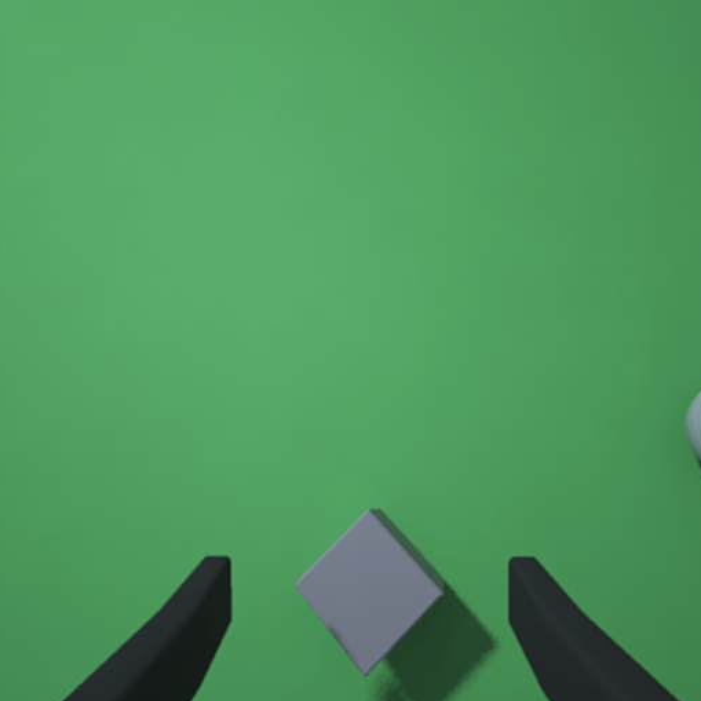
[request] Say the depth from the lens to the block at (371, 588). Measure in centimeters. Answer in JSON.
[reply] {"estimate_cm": 16.7}
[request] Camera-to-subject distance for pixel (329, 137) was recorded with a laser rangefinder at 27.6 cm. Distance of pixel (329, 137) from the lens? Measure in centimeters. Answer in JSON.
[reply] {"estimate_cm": 27.6}
